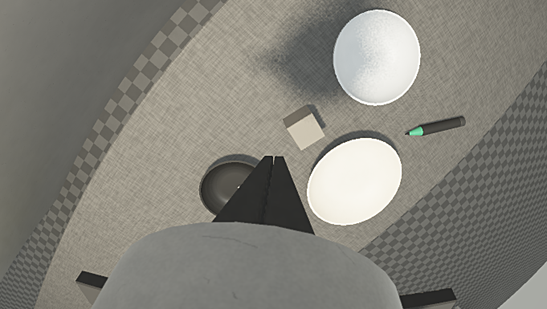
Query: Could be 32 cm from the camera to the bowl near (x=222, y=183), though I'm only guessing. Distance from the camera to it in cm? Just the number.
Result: 44.4
